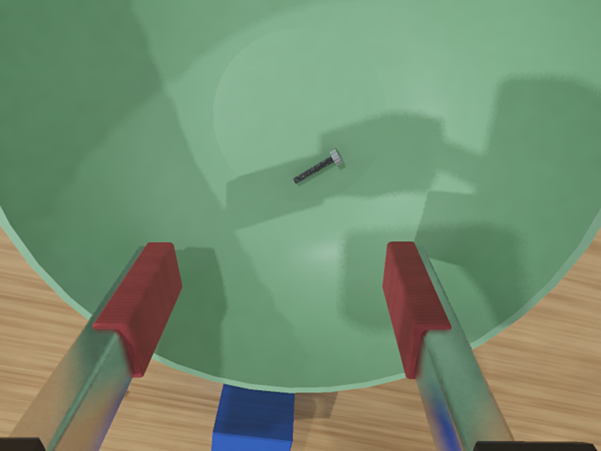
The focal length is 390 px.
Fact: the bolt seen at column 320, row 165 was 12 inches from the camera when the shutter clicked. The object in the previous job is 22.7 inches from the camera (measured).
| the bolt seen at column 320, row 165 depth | 12 inches |
